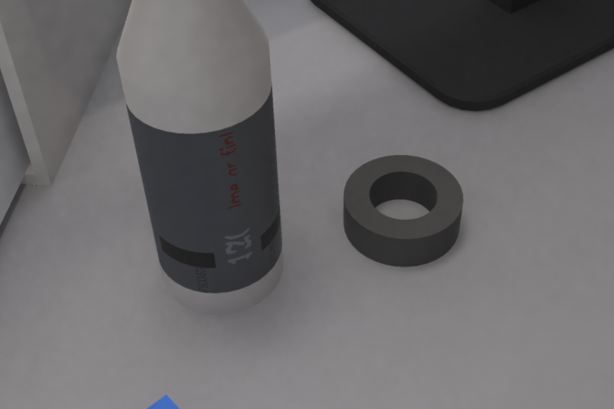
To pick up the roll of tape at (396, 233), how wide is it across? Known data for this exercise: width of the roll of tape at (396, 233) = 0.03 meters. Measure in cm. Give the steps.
Actual size ≈ 3.0 cm (as stated)
Answer: 3.0 cm
